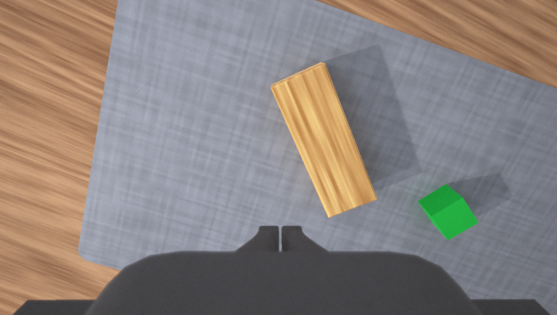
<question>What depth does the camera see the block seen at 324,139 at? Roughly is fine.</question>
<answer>The camera is separated from the block seen at 324,139 by 0.22 metres.</answer>
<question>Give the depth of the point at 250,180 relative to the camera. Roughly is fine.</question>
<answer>The point at 250,180 has a depth from the camera of 0.26 metres.</answer>
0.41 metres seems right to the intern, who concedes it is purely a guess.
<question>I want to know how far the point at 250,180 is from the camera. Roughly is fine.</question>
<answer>The camera sees the point at 250,180 at a depth of 0.26 metres.</answer>
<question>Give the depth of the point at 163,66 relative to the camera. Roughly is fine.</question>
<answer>The distance from the camera to the point at 163,66 is 0.23 metres.</answer>
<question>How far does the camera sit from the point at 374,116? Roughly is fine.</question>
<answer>The point at 374,116 has a depth from the camera of 0.24 metres.</answer>
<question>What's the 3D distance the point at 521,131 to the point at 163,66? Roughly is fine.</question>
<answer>The point at 521,131 and the point at 163,66 are 0.27 metres apart.</answer>
